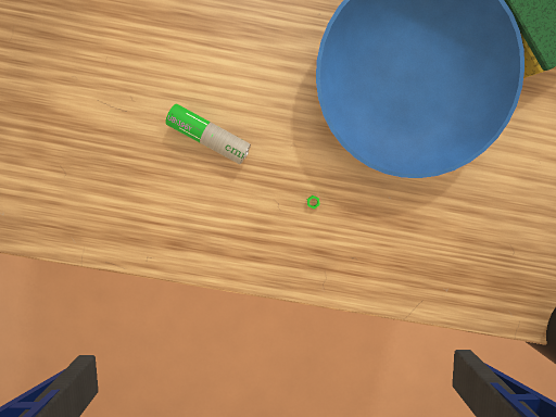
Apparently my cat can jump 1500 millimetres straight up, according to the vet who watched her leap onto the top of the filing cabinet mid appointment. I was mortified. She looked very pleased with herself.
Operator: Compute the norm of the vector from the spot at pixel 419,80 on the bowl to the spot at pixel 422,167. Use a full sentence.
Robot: A straight line from the spot at pixel 419,80 on the bowl to the spot at pixel 422,167 would be 70 millimetres long.
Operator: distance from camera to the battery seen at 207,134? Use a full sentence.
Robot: The battery seen at 207,134 has a depth from the camera of 269 millimetres.
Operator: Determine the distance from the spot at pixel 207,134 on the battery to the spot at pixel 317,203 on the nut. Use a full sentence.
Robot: Between the spot at pixel 207,134 on the battery and the spot at pixel 317,203 on the nut, the distance is 102 millimetres.
